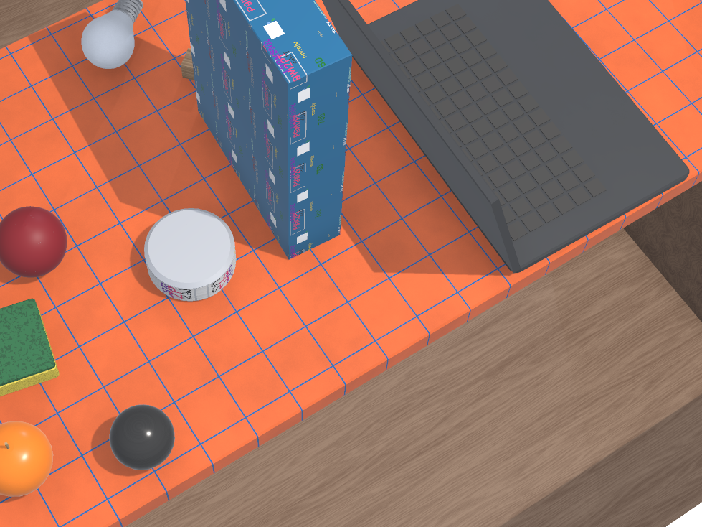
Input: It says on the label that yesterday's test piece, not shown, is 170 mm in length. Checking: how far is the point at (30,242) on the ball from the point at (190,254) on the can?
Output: Roughly 146 mm
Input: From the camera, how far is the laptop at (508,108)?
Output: Roughly 1331 mm
